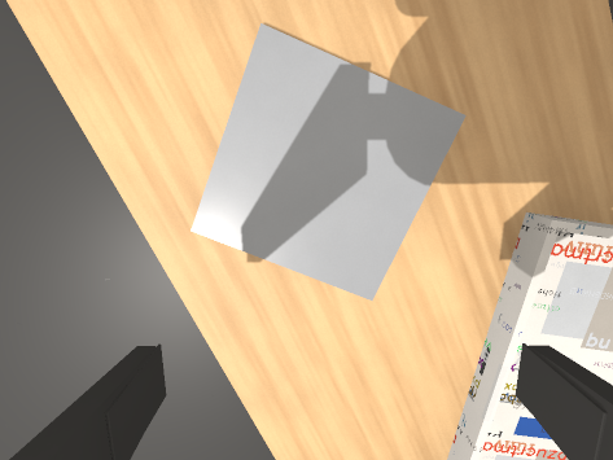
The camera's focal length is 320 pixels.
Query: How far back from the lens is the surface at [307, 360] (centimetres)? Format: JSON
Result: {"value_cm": 16.9}
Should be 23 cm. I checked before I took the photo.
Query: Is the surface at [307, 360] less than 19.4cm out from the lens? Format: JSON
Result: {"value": false}
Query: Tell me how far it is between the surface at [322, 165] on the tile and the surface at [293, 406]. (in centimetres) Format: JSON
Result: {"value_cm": 17.5}
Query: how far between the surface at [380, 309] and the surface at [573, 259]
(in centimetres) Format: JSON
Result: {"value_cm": 12.4}
